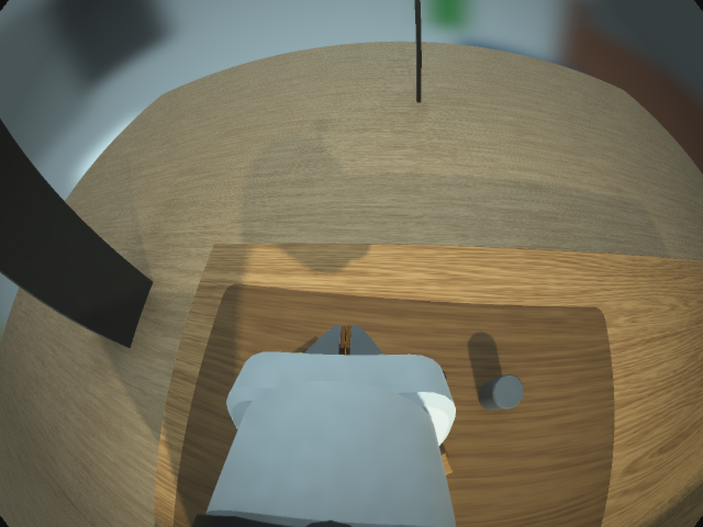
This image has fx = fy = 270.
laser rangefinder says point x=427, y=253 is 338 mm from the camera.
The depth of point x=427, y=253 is 338 mm.
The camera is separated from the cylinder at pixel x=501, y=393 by 198 mm.
